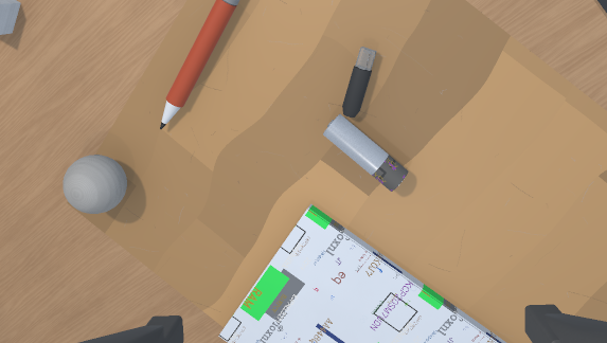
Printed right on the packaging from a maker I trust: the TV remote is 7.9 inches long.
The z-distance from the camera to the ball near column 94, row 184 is 19 inches.
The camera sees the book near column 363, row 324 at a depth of 20 inches.
